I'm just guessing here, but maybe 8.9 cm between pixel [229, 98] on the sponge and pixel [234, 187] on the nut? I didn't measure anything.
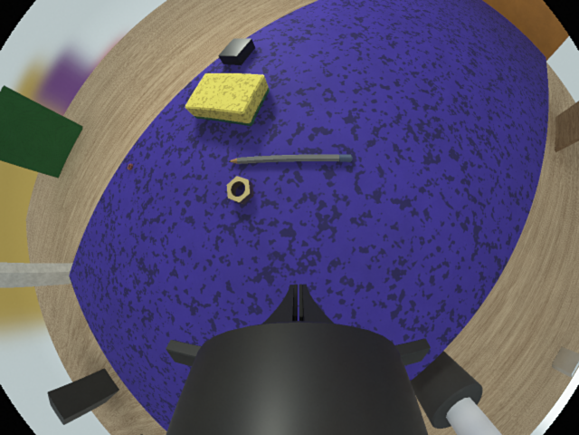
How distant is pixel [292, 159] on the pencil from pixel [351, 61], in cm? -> 18.1 cm
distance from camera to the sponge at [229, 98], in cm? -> 21.2 cm
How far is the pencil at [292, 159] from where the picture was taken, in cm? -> 21.6 cm
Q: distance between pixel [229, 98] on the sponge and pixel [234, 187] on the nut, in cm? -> 10.9 cm
